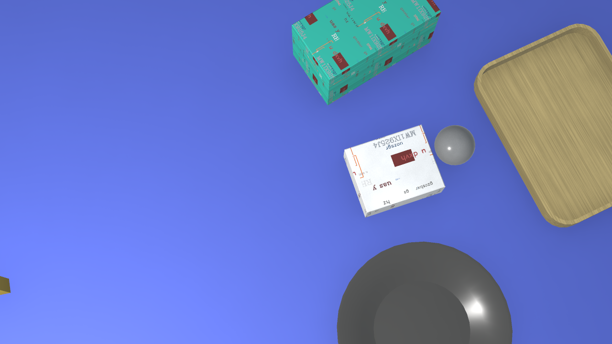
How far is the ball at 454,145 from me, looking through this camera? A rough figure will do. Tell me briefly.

Depth: 31 inches.

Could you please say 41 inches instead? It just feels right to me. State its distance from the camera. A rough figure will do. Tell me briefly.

Close to 31 inches.

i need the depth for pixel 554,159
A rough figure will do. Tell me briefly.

33 inches, roughly.

